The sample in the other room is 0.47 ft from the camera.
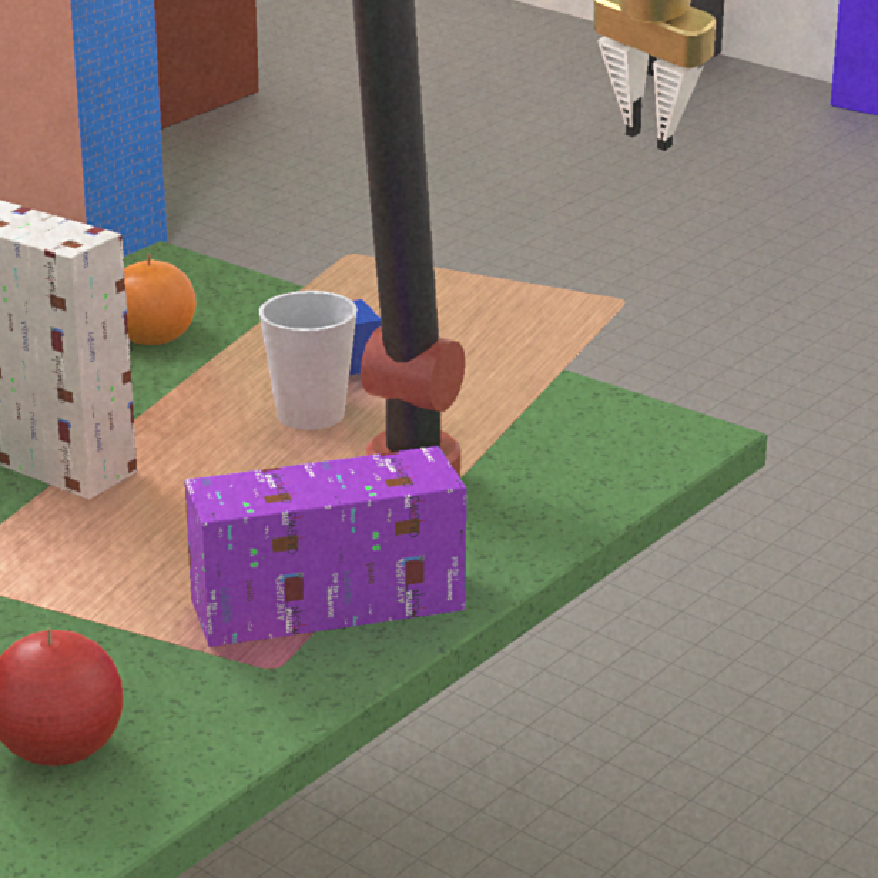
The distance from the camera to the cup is 5 ft.
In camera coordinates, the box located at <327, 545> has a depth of 5 ft.
